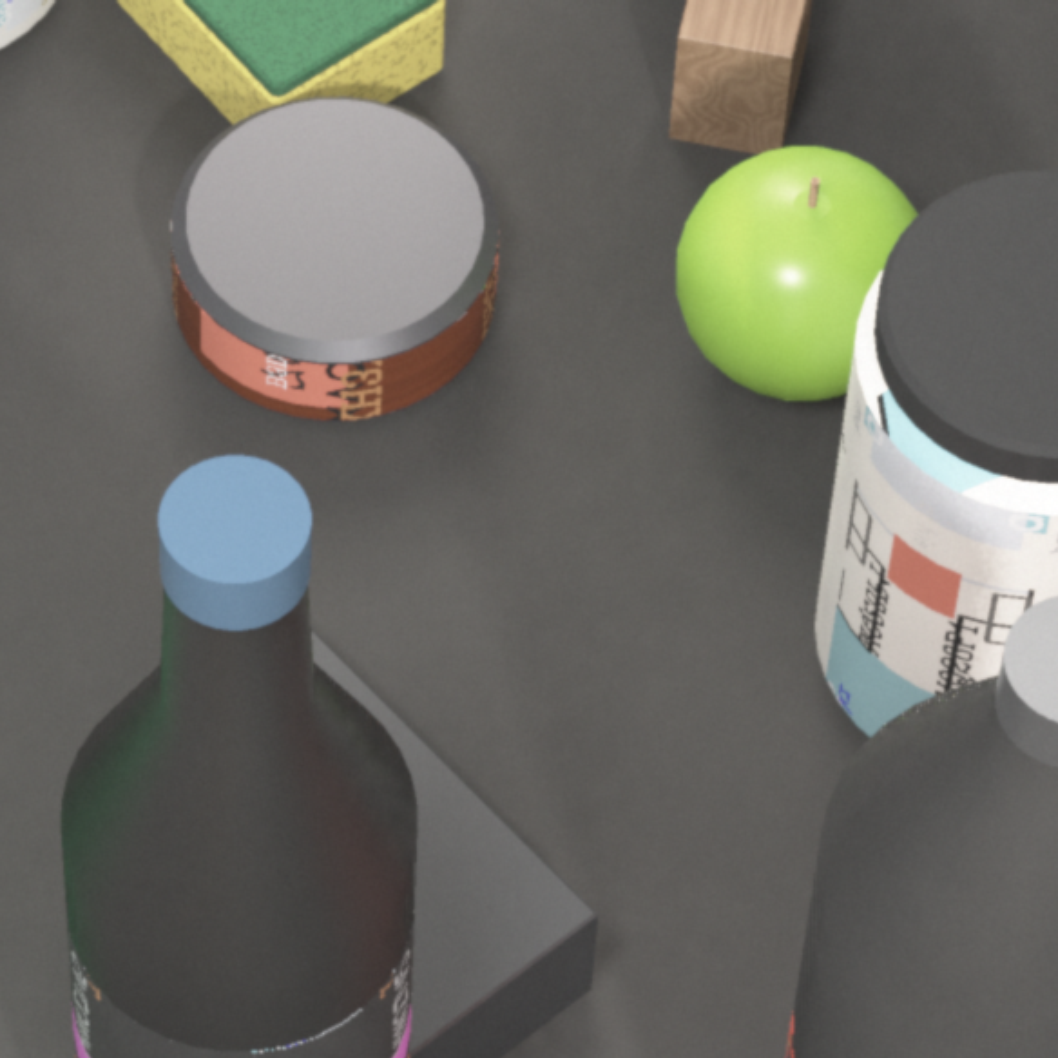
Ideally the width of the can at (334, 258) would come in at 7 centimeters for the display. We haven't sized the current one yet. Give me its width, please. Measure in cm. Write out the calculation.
Depth ≈ 150.5 cm
Edge pixels: (173, 259), (497, 259)
Size in pixels = 497 − 173 = 324 px
Focal length ≈ 5850 px
Real size = depth × size in pixels ÷ focal length = 150.5 × 324 ÷ 5850 = 8.3 cm
